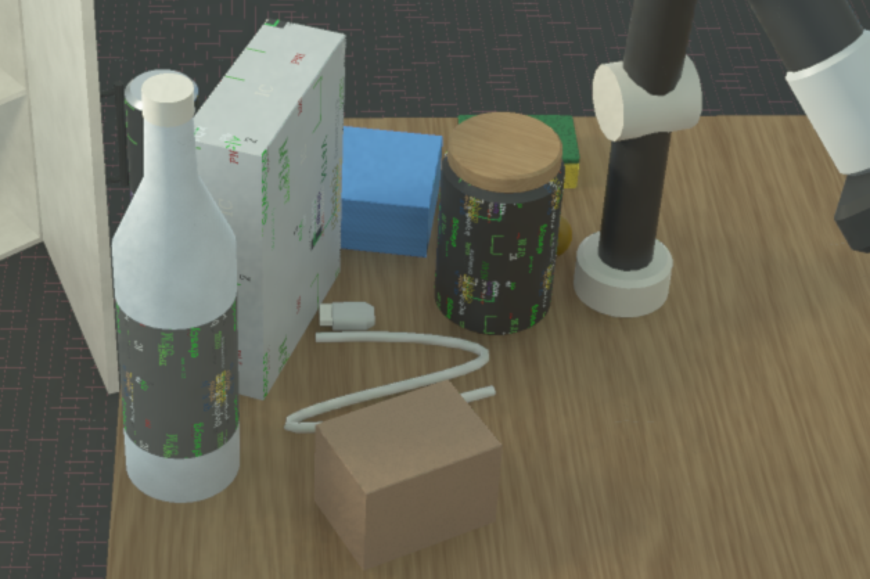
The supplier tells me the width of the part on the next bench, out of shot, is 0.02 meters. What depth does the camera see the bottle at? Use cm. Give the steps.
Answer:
Actual size ≈ 7.4 cm
Edge pixels: (116, 289), (236, 286)
Size in pixels = √((236 − 116)² + (289 − 286)²) = 120 px
Focal length ≈ 2030 px
Depth = focal length × actual size / size in pixels = 2030 × 7.4 / 120 = 125.2 cm
